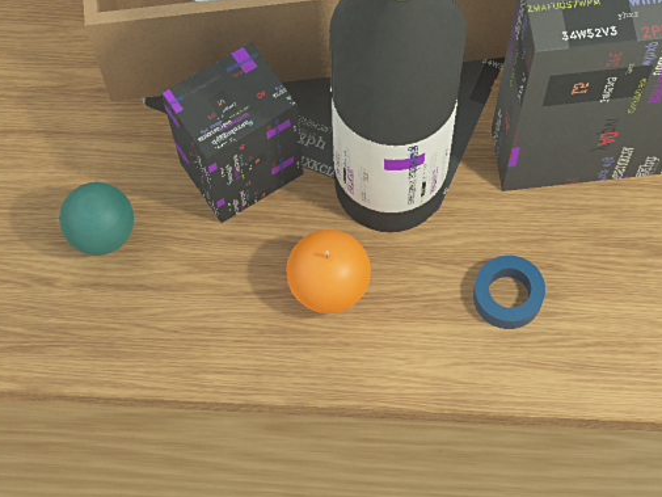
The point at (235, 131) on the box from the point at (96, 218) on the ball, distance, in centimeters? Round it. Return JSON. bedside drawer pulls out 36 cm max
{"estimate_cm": 13}

